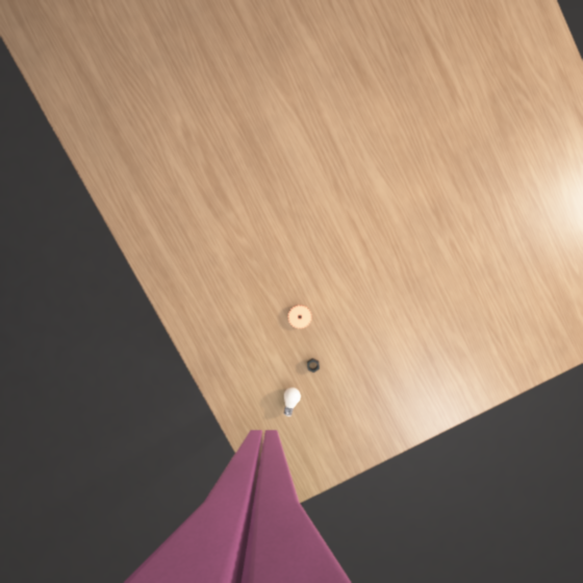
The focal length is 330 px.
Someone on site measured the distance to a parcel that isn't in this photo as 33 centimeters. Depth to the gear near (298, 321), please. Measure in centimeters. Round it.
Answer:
44 centimeters
